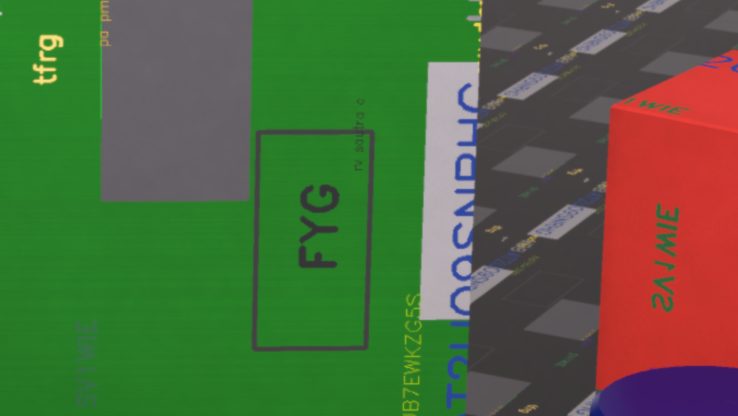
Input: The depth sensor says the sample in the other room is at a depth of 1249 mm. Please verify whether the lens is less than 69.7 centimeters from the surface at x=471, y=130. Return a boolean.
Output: False
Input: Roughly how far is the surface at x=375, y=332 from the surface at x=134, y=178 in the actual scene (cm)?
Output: 7.1 centimeters
